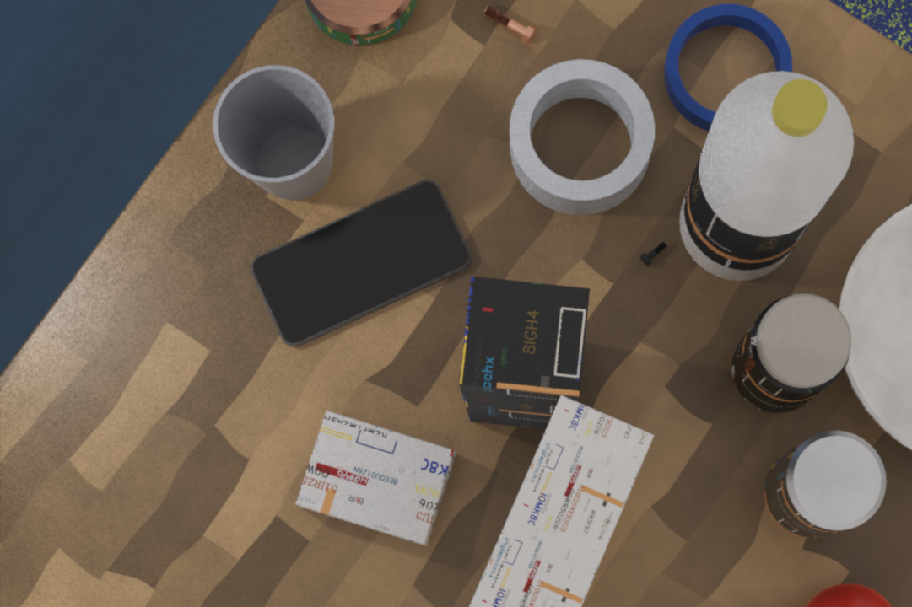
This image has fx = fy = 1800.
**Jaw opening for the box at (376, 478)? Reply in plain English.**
Roughly 9.7 cm.

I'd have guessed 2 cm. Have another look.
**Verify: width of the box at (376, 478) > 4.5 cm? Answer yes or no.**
yes

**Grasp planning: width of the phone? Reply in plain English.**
Around 7.4 cm, I'd say.

